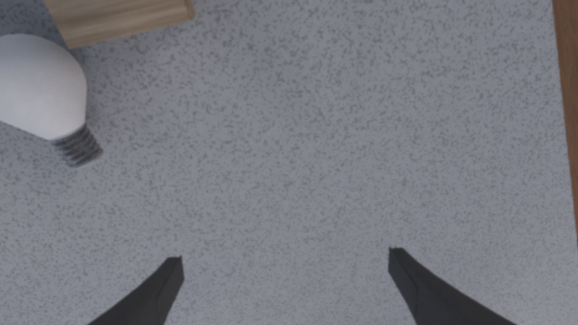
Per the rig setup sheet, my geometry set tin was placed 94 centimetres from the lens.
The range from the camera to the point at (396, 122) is 18.6 centimetres.
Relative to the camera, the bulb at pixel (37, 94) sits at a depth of 11.7 centimetres.
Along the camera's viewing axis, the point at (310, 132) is 18.1 centimetres out.
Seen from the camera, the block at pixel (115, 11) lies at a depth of 11.7 centimetres.
